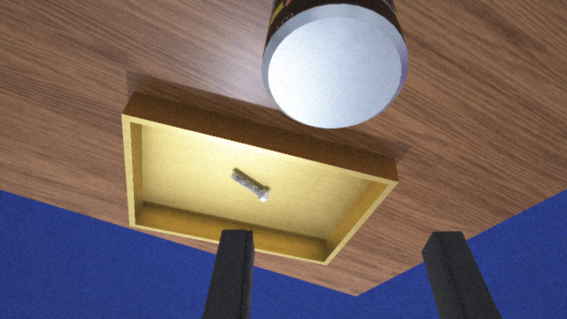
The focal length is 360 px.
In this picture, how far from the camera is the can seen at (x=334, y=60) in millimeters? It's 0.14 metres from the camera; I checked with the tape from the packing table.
140 mm.

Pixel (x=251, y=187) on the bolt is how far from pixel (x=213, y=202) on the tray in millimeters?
57 mm.

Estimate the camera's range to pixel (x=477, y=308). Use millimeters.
88 mm.

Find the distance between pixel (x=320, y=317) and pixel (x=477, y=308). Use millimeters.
2091 mm.

